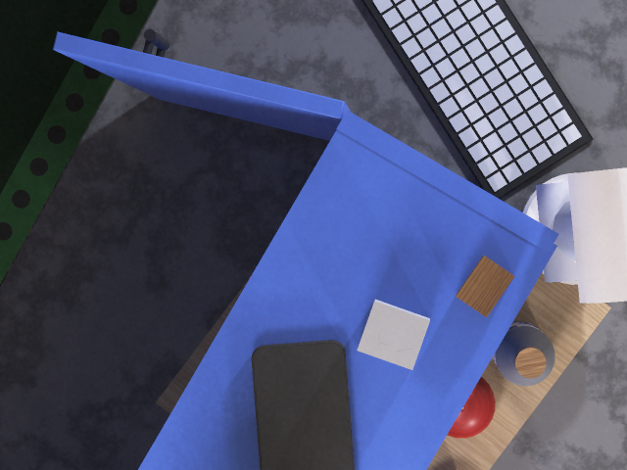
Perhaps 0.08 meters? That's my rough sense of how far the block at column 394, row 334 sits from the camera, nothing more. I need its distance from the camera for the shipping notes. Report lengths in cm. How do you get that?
Physical size ≈ 4.3 cm
Opposite edges: (366, 325), (421, 344)
Size in the image = √((421 - 366)² + (344 - 325)²) = 58 px
Focal length ≈ 2020 px
Distance = focal length × physical size / size in the image = 2020 × 4.3 / 58 = 149.8 cm
